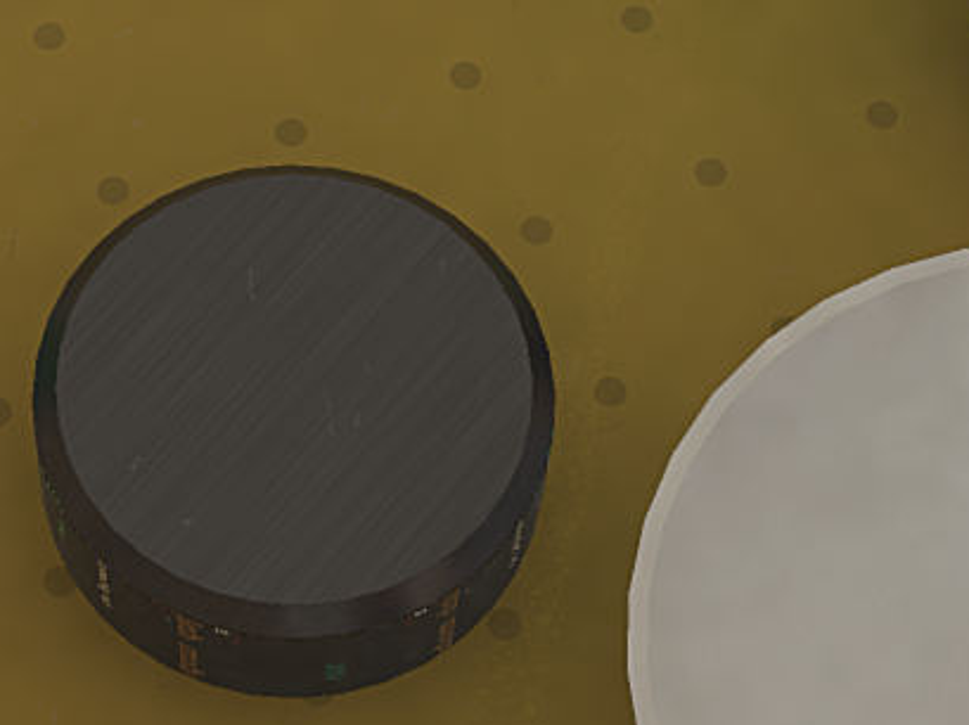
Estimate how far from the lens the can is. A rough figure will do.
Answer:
~58 cm.
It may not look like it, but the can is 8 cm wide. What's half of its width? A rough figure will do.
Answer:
4 cm.
